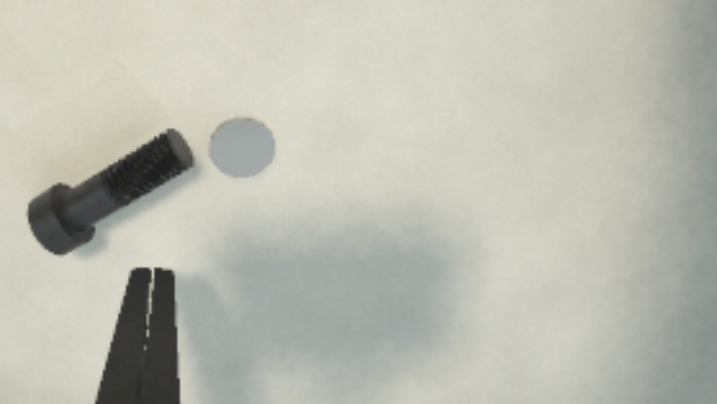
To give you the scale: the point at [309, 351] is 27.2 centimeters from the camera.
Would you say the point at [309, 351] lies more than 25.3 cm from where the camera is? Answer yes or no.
yes
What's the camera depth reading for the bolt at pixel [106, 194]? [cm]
around 18.4 cm
